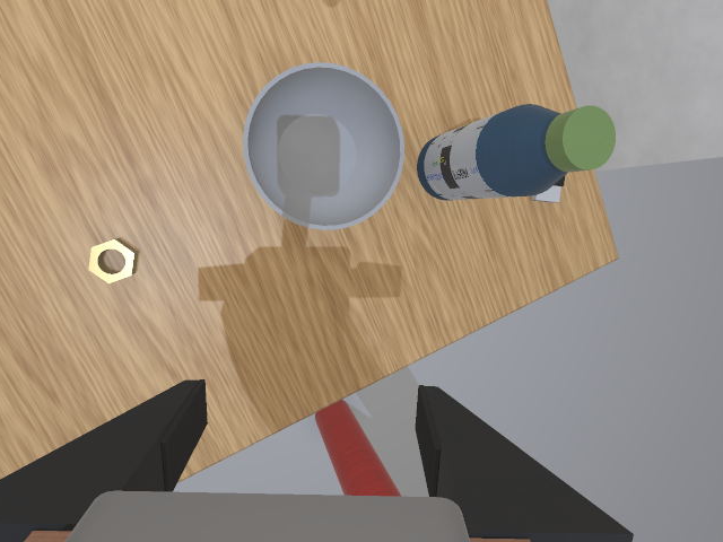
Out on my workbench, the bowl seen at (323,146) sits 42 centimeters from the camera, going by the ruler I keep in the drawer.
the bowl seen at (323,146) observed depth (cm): 42
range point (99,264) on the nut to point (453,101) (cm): 34.1
